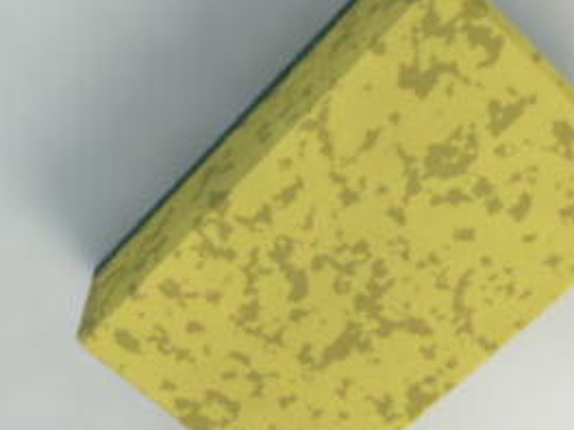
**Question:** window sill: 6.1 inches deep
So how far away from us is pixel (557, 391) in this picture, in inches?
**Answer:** approximately 8.6 inches

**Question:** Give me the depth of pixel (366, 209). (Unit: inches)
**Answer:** approximately 6.5 inches

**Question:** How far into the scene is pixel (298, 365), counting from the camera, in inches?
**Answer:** approximately 6.9 inches

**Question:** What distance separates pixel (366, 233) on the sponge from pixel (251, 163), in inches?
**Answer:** approximately 0.9 inches

